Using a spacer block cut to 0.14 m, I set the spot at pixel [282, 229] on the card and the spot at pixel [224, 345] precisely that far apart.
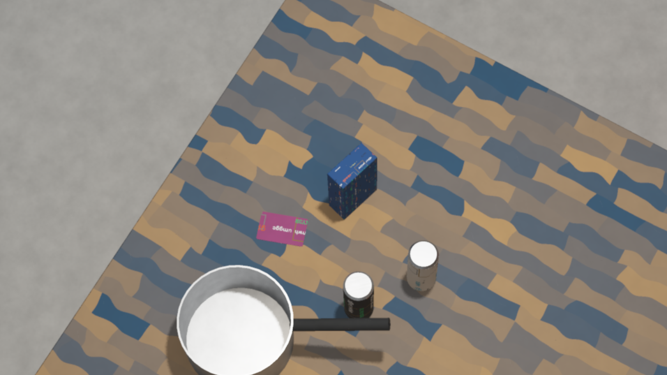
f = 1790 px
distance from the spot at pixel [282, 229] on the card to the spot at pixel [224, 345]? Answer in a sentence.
No need to estimate: it's 0.14 m.
